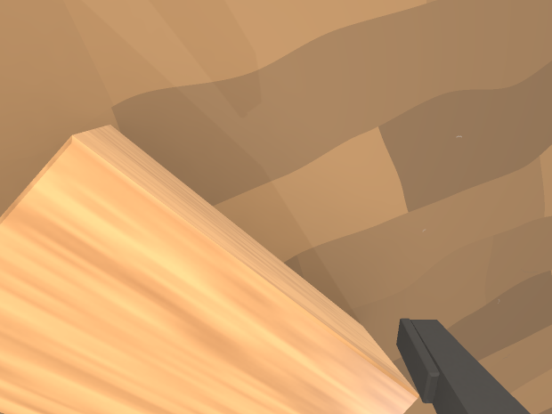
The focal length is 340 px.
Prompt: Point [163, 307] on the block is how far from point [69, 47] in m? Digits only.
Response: 0.063

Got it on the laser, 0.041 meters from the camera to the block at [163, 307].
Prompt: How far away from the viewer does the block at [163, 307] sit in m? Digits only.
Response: 0.041

